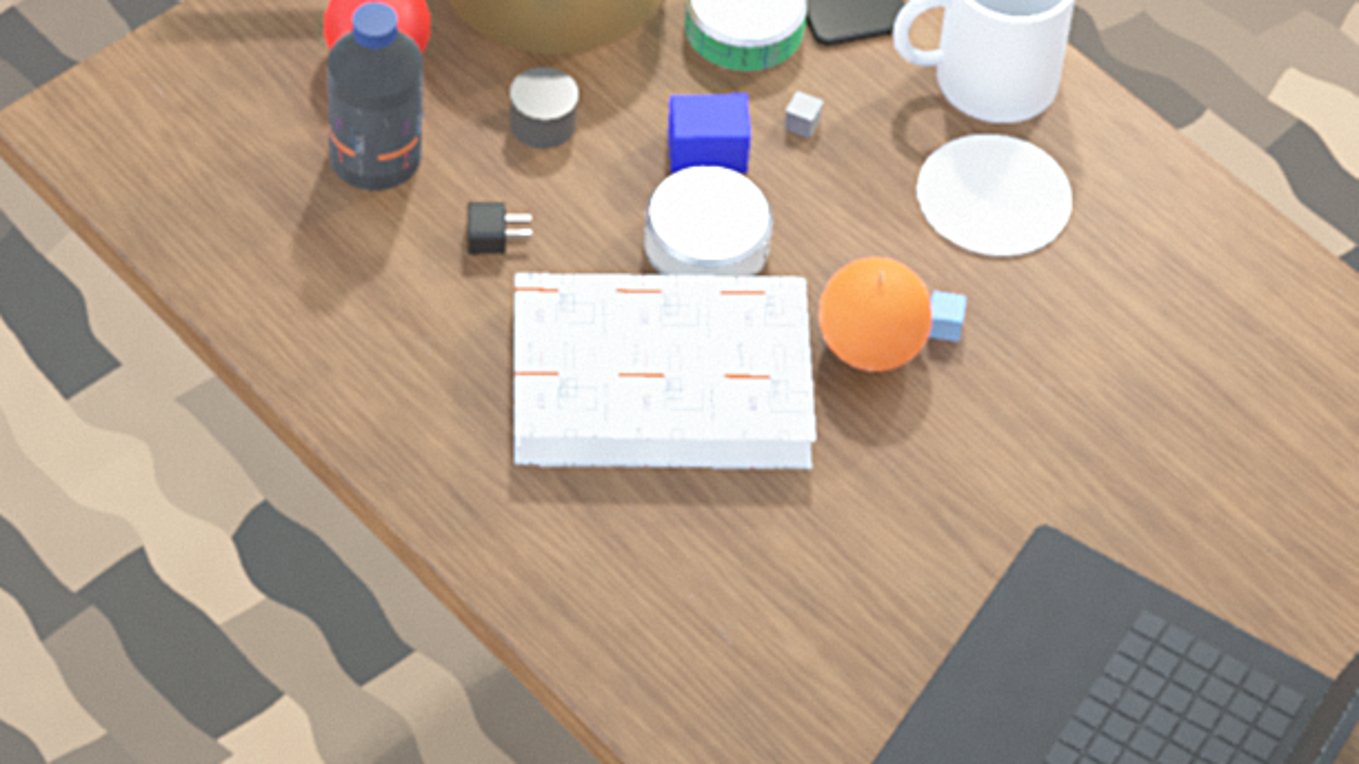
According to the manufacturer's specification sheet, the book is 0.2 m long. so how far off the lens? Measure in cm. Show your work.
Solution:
Real size = 20.0 cm, as given
Endpoints: (516, 372), (809, 372)
Apparent size = 809 - 516 = 293 px
Focal length ≈ 3960 px
Depth = focal length × real size / apparent size = 3960 × 20.0 / 293 = 270.3 cm
